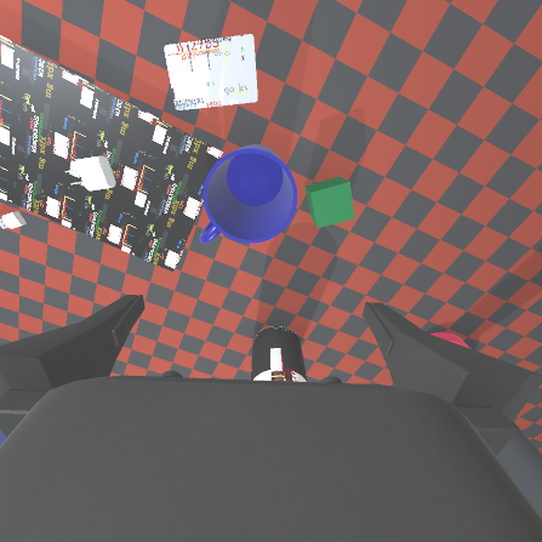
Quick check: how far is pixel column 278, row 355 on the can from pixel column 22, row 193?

36.2 cm

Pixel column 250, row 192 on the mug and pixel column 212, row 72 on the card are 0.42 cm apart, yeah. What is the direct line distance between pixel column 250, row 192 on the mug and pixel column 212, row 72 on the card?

Roughly 12.1 cm. The 0.42 cm figure must have the wrong number or unit.

